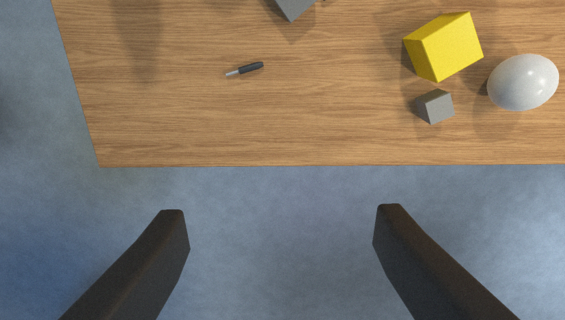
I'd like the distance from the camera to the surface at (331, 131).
40.8 cm
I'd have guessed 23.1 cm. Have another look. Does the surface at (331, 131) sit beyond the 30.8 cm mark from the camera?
Yes
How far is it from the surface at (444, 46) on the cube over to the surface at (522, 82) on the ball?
10 cm
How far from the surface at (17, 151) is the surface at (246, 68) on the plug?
137.9 cm
